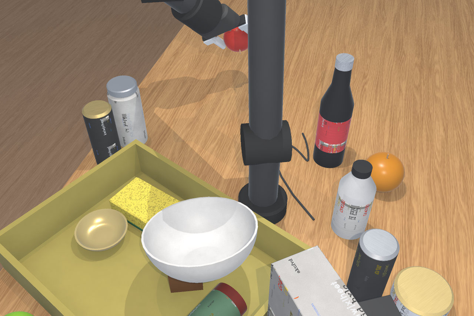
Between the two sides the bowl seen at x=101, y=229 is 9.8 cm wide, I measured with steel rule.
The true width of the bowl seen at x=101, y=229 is 9.8 cm.
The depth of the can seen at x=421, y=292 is 77 cm.
